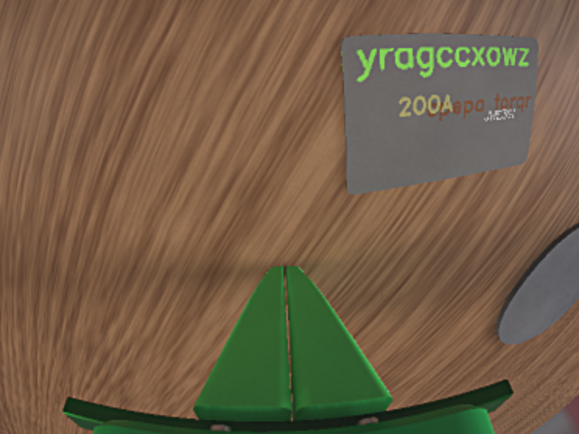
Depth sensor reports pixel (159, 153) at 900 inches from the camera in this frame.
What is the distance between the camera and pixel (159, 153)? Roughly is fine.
Roughly 4 inches. The 900 inches figure must have the wrong number or unit.
